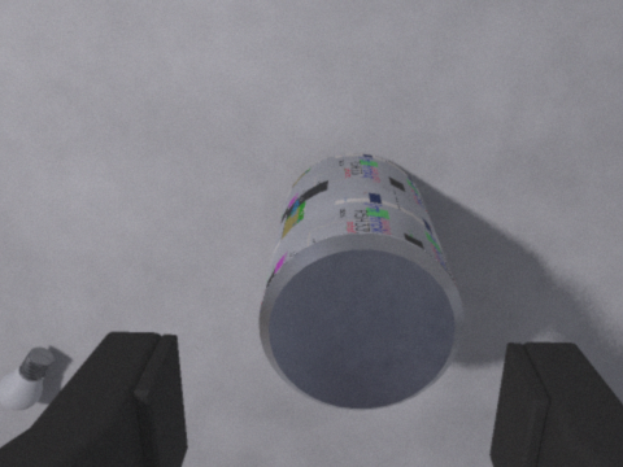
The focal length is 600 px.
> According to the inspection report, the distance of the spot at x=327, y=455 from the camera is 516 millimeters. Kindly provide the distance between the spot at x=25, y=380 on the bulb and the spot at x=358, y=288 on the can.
approximately 314 millimeters
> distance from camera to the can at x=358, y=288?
approximately 280 millimeters
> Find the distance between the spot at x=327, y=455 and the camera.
516 millimeters
